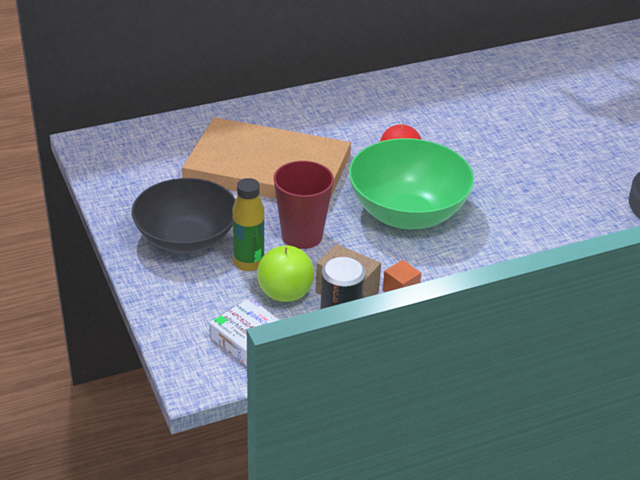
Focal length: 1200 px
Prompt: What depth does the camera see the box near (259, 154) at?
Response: Around 1.82 metres.

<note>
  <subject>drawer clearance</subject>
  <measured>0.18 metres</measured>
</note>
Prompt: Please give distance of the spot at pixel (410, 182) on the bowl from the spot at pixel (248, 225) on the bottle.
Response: Around 0.32 metres.

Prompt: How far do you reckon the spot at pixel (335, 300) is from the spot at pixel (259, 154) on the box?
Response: Around 0.44 metres.

